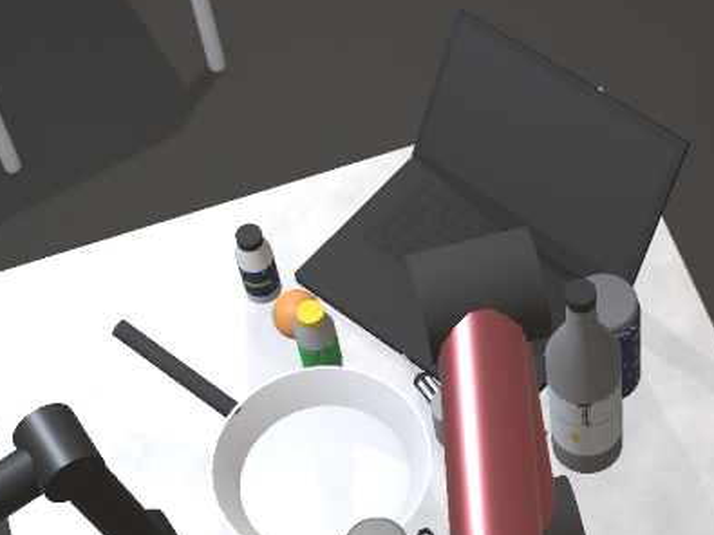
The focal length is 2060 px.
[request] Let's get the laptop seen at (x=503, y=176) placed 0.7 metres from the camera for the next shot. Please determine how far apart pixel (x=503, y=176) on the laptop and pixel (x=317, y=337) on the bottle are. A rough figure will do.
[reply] 0.3 metres
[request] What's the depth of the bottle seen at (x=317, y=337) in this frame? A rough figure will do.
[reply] 2.2 metres
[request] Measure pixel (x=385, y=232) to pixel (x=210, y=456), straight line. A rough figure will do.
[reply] 0.4 metres
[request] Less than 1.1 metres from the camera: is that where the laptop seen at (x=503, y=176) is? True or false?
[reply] False
